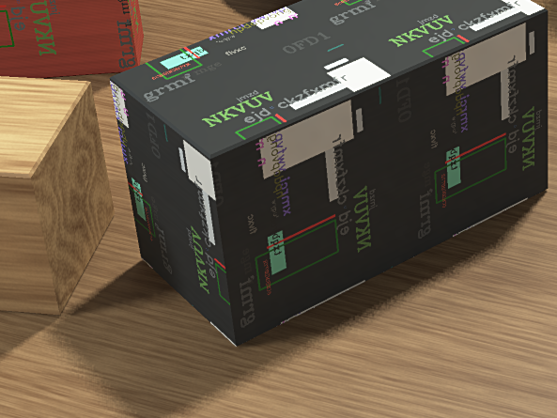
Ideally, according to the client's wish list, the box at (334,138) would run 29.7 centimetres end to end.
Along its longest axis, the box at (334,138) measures 14.5 centimetres.
